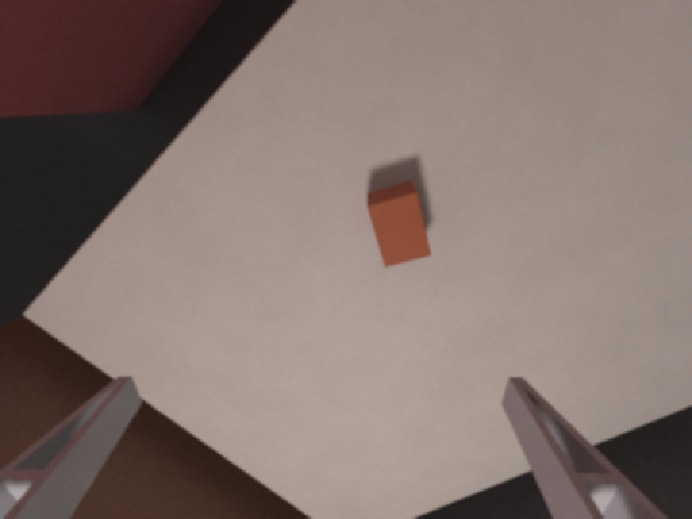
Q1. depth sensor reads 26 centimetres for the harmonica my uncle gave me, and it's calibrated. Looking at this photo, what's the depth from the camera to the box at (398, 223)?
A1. Its depth is about 31.2 centimetres.

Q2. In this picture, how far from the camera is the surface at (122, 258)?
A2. It's 39.9 centimetres away.

